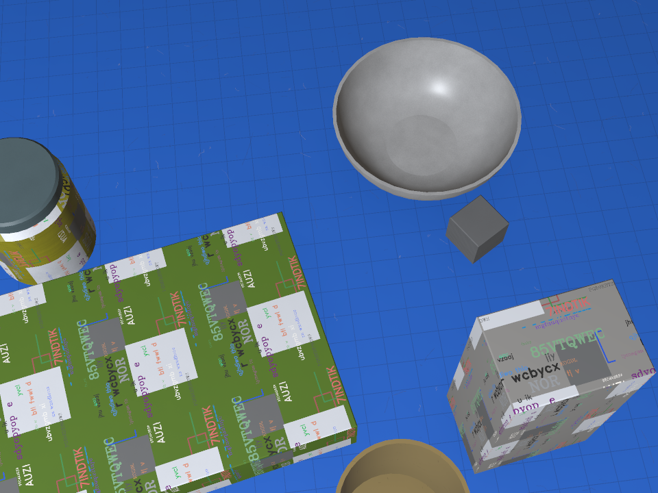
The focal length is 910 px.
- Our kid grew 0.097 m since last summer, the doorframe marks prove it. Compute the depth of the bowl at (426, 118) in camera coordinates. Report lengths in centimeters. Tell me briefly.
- In camera coordinates, the bowl at (426, 118) has a depth of 82.7 cm.
